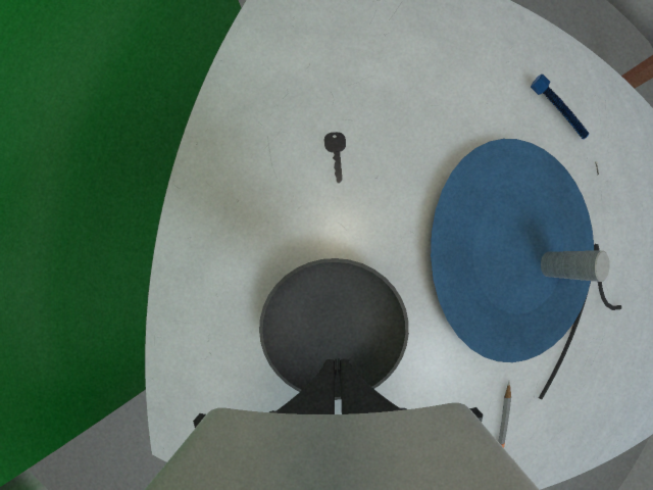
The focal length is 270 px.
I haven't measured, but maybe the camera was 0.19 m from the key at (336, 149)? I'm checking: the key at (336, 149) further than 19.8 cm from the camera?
Yes.
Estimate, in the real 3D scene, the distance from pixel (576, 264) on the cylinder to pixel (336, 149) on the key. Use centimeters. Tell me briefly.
Pixel (576, 264) on the cylinder and pixel (336, 149) on the key are 26 cm apart.
